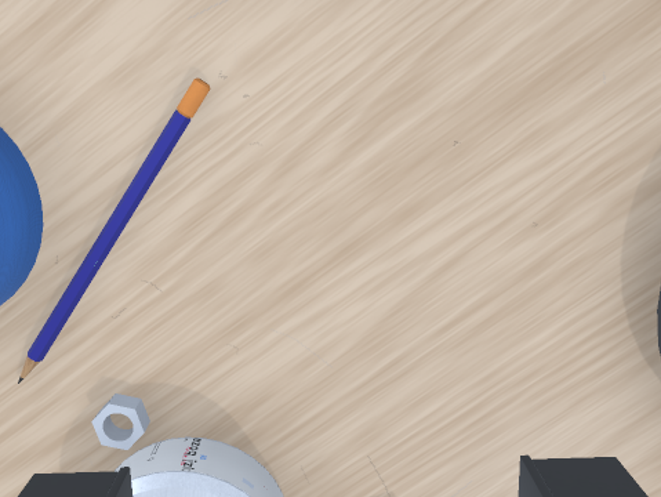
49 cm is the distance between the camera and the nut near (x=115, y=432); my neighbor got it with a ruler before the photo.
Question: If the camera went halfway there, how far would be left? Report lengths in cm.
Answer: 24.5

